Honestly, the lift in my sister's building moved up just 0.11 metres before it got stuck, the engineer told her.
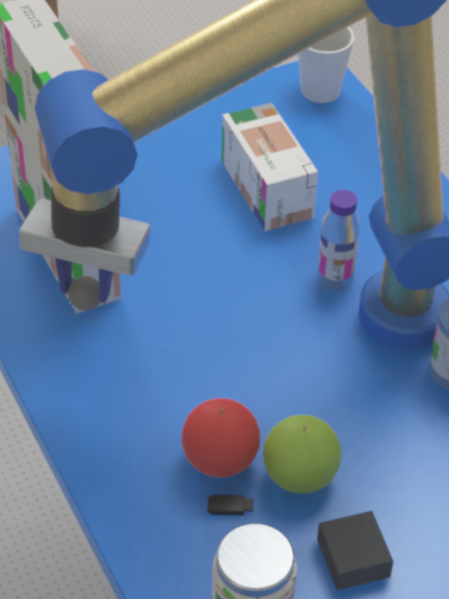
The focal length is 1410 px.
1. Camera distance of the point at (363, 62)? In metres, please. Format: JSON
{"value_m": 3.16}
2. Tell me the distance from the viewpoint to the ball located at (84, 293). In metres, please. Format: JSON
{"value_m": 1.42}
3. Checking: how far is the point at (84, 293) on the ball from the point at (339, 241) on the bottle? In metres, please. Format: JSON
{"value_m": 0.32}
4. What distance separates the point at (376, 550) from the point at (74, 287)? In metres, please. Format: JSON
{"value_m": 0.4}
